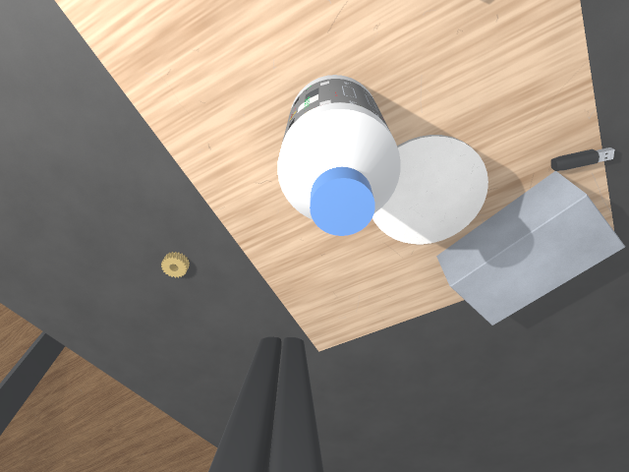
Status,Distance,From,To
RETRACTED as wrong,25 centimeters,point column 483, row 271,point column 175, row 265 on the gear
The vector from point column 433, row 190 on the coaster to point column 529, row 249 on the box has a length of 9 centimeters.
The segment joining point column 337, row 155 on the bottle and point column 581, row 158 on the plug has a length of 23 centimeters.
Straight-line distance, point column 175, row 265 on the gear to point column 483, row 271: 28 centimeters.
